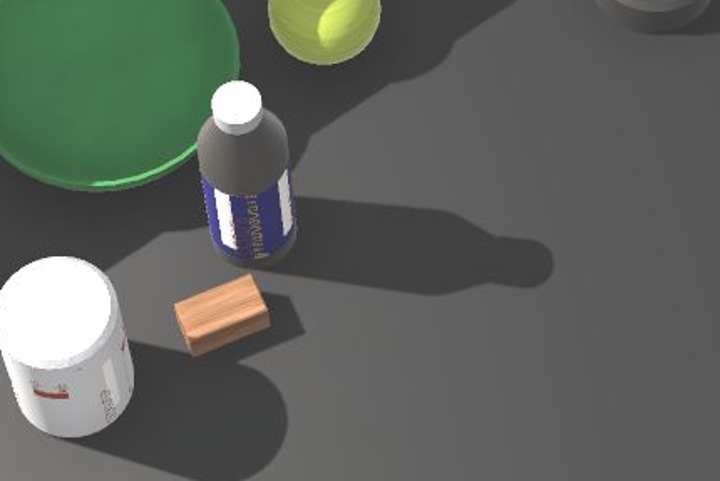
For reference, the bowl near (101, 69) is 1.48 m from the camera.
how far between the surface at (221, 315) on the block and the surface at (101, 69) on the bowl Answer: 0.17 m
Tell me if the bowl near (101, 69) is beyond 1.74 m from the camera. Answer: nope
